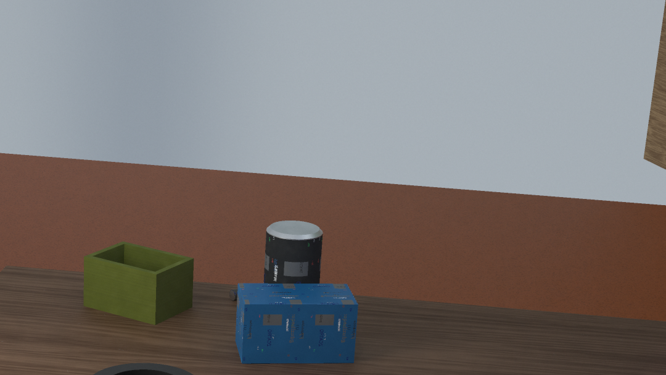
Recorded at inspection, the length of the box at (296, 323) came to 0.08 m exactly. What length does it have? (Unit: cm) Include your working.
Actual size = 8.0 cm, as given
Answer: 8.0 cm
